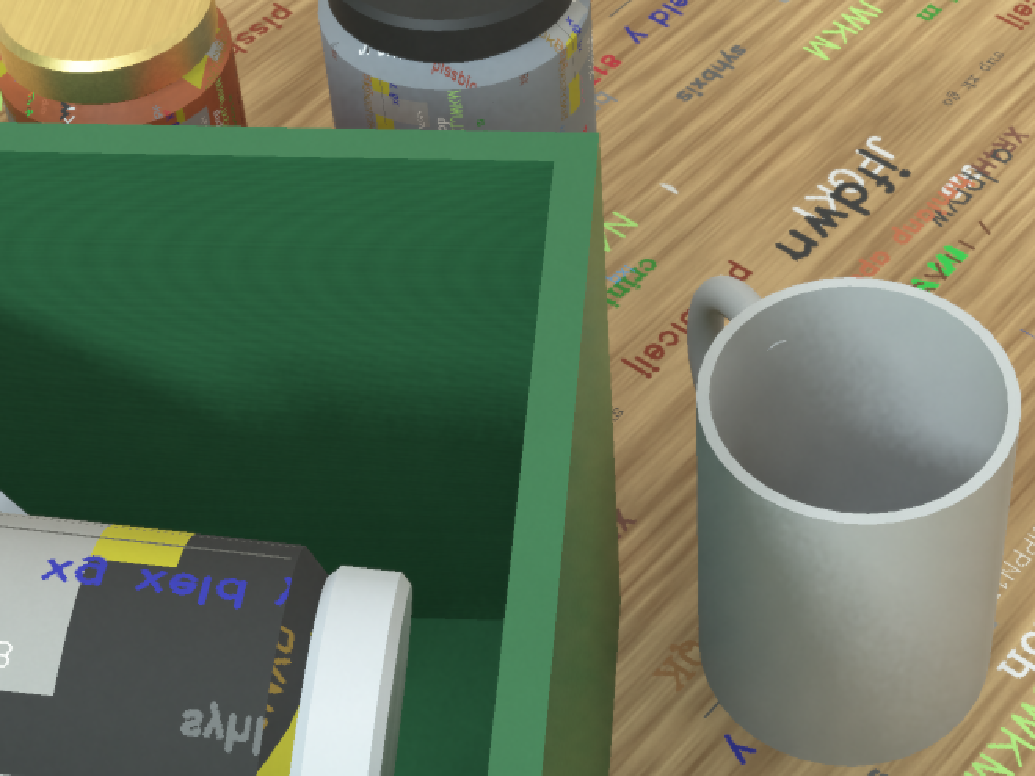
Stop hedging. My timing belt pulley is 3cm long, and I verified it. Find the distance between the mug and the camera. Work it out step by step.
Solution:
Actual size ≈ 12.2 cm
Endpoints: (853, 278), (853, 765)
Size in the image = 765 - 278 = 487 px
Focal length ≈ 2460 px
Depth = focal length × actual size / size in the image = 2460 × 12.2 / 487 = 61.6 cm
